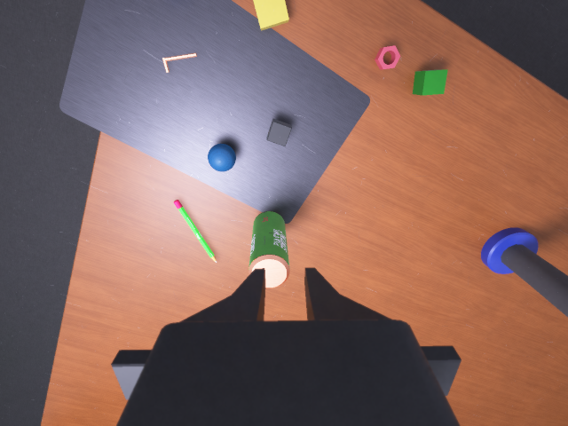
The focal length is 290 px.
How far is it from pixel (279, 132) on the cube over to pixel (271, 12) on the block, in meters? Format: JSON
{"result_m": 0.138}
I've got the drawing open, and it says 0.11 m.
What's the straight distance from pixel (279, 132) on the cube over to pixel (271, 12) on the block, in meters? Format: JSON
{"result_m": 0.11}
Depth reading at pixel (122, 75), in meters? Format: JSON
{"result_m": 0.301}
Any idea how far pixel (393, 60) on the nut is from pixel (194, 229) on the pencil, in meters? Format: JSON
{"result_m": 0.305}
